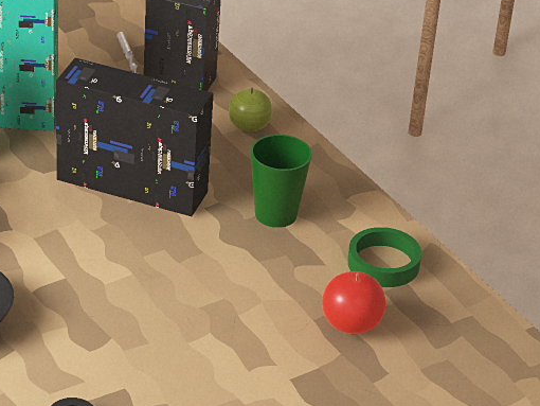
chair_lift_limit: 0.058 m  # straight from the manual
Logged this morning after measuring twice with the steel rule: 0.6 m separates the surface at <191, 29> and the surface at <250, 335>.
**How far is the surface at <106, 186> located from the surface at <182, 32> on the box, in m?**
0.31

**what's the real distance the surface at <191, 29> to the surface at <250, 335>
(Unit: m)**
0.6

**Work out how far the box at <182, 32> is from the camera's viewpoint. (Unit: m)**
2.98

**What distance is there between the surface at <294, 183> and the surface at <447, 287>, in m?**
0.27

